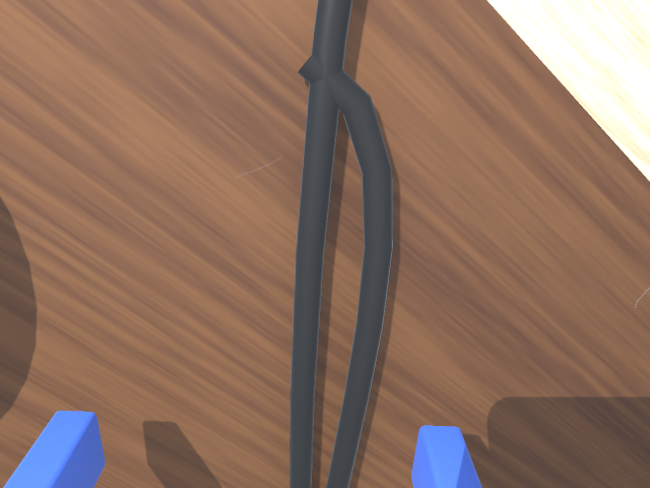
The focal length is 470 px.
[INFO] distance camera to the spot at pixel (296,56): 10 centimetres
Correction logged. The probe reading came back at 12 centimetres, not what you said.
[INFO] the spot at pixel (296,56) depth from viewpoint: 12 centimetres
